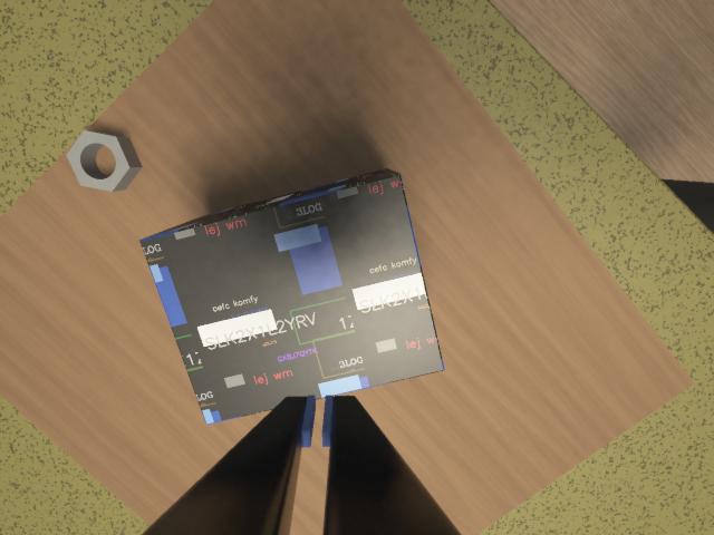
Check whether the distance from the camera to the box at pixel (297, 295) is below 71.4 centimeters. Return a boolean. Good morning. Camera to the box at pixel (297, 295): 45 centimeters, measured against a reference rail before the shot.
True
